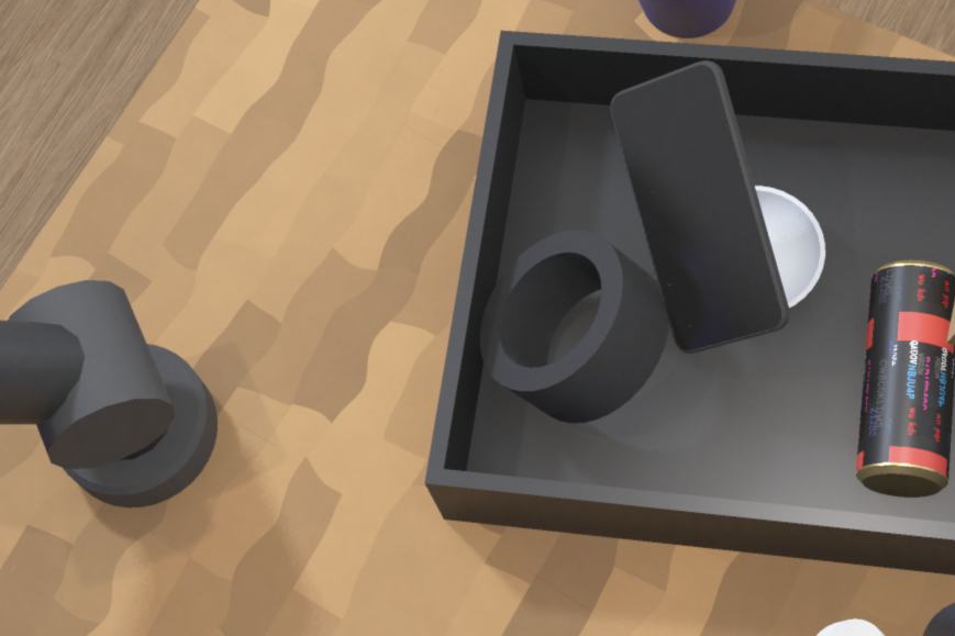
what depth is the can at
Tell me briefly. Approximately 1.103 m.
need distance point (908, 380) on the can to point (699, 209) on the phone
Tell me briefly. My estimate is 0.157 m.
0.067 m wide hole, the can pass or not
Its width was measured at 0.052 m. Yes
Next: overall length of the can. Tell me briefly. 0.14 m end to end.
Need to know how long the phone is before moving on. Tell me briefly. 0.161 m end to end.
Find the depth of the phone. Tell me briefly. Depth: 1.108 m.
